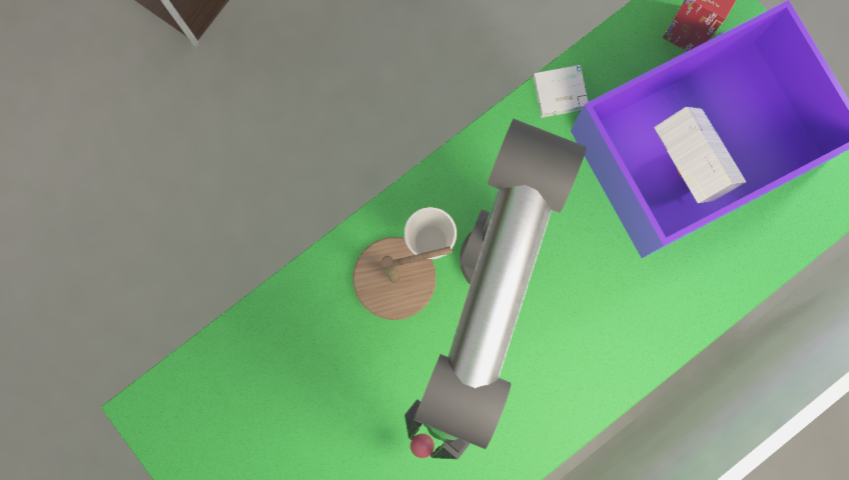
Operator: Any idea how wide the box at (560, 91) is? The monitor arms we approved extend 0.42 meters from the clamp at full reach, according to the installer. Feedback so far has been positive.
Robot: About 0.09 meters
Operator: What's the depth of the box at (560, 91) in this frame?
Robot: About 1.72 meters
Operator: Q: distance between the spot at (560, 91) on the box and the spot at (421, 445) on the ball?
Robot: About 0.66 meters
